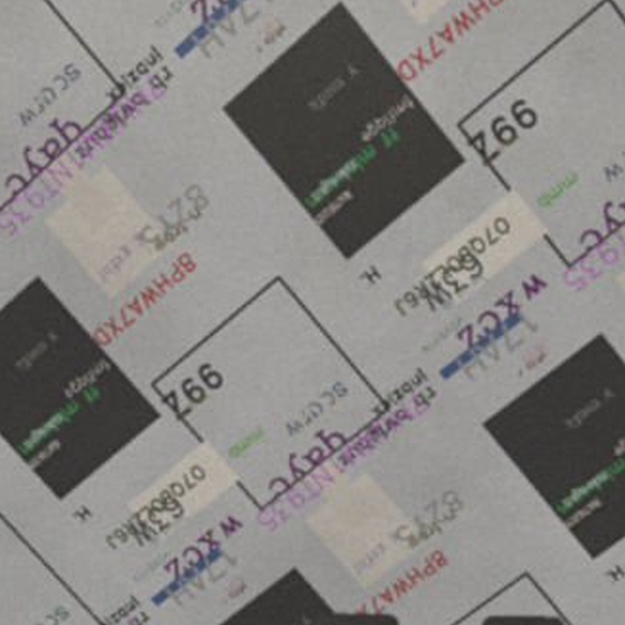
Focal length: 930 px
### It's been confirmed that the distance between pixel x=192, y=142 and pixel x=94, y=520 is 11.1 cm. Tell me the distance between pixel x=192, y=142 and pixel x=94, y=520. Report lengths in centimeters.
The direct distance between pixel x=192, y=142 and pixel x=94, y=520 works out to 11.1 cm.

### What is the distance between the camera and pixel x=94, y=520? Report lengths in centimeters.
The depth of pixel x=94, y=520 is 27 cm.

